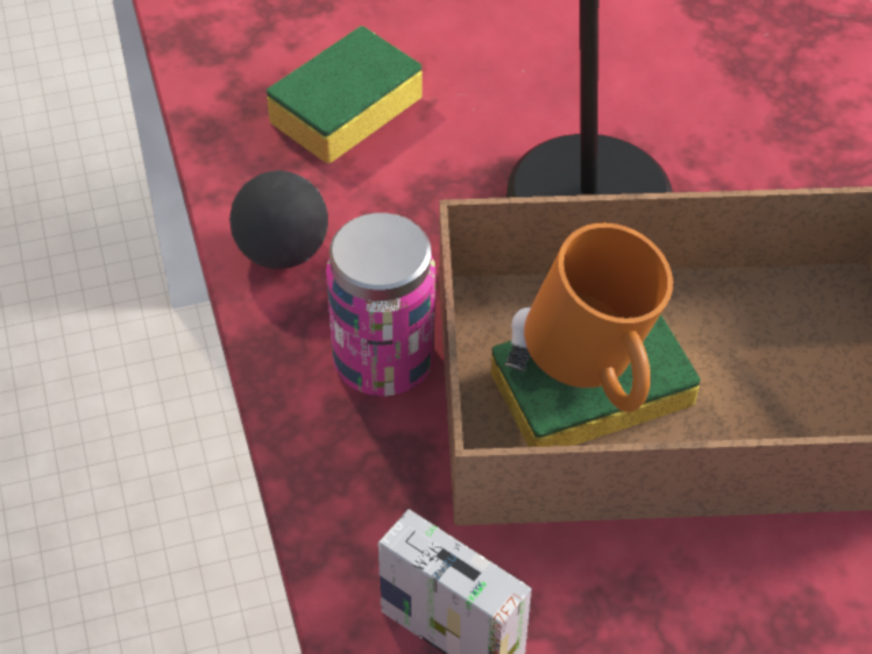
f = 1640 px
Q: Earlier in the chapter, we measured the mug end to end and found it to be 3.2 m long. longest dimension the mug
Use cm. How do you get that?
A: 3.2 m can't be right, so I'll go by the picture.
Distance from the camera ≈ 98.3 cm
Edges: (573, 384), (644, 235)
Size in pixels = √((644 − 573)² + (384 − 235)²) = 165 px
True size = distance from the camera × size in pixels ÷ focal length = 98.3 × 165 ÷ 1640 = 9.9 cm
